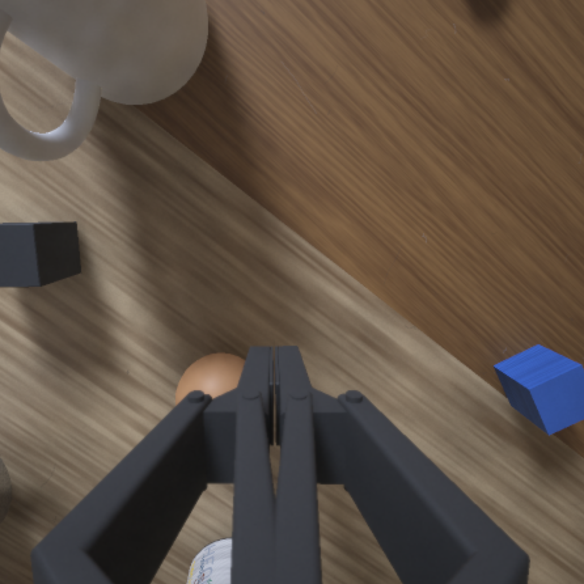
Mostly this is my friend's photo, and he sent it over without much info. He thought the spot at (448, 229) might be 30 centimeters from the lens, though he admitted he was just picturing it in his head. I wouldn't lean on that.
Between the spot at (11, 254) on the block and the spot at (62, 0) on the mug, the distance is 10.2 centimeters.
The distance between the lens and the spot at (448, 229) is 19.2 centimeters.
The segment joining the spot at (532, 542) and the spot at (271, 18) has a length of 32.7 centimeters.
